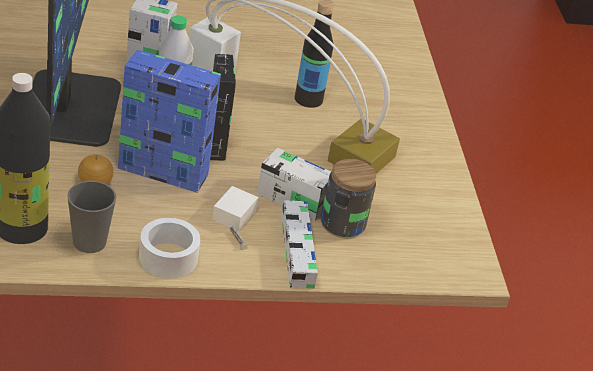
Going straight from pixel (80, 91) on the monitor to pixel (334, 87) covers 0.53 m.
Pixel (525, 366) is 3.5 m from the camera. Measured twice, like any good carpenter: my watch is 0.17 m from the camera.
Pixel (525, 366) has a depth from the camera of 3.5 m.
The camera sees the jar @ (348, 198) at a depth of 2.35 m.
